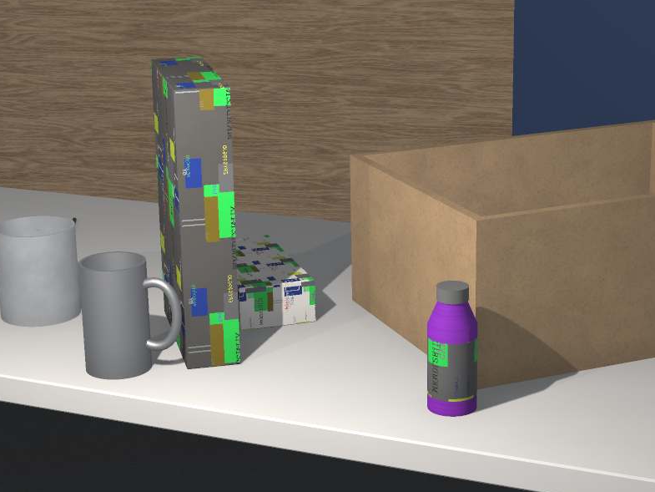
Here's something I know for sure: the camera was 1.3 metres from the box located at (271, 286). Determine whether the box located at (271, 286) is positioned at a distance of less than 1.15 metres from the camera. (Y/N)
N.
